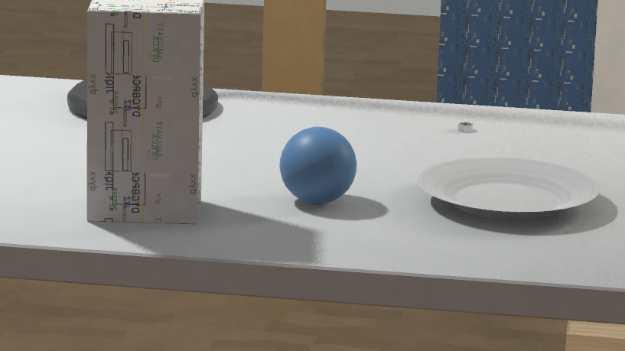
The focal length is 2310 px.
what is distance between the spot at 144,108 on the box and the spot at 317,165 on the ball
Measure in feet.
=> That's roughly 0.5 feet.
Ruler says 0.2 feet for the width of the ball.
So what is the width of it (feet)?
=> 0.2 feet
